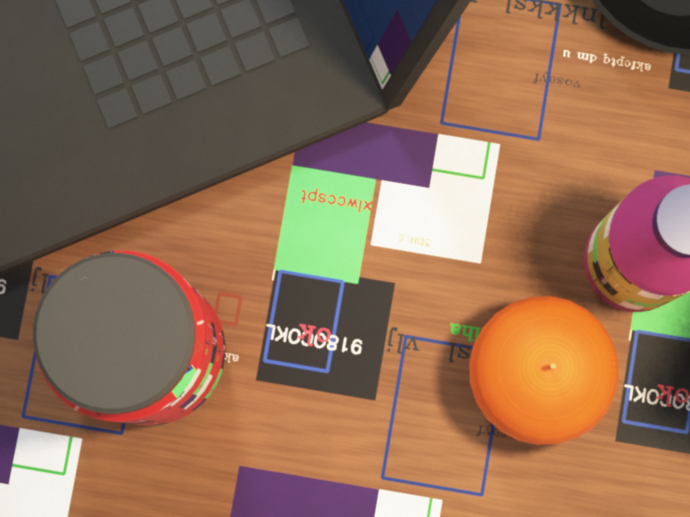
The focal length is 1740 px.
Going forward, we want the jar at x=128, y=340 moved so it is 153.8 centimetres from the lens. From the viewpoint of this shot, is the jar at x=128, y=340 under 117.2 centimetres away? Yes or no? yes
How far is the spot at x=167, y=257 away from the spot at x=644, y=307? 24.3 centimetres
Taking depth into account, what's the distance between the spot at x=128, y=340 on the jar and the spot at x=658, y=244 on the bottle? 23.3 centimetres
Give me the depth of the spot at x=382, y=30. 84 centimetres
